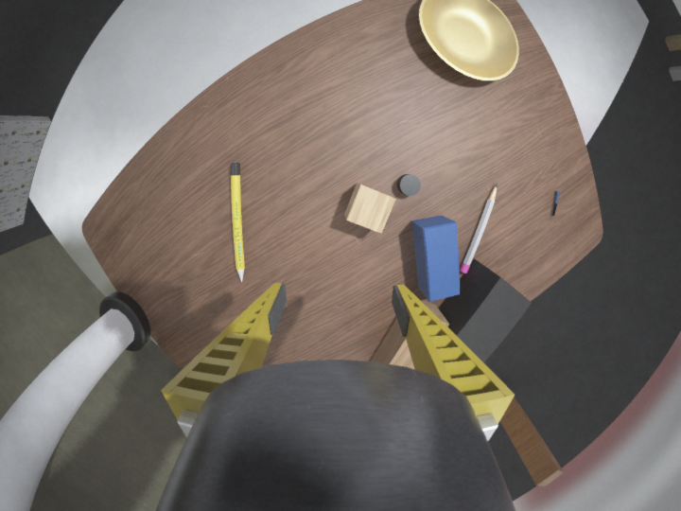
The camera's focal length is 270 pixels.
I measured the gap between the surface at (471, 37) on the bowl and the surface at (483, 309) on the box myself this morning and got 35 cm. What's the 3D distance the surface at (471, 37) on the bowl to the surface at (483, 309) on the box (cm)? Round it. I get 35 cm.
